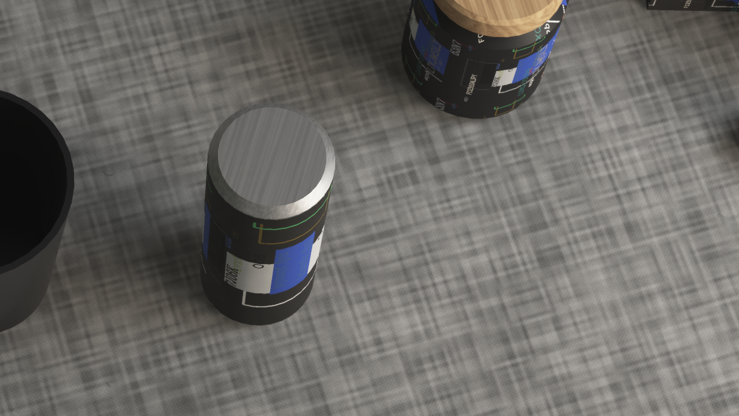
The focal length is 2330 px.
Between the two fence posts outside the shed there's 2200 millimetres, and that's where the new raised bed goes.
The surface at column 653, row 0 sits 1153 millimetres from the camera.
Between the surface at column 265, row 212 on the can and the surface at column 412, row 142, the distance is 180 millimetres.
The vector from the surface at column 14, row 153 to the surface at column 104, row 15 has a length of 125 millimetres.
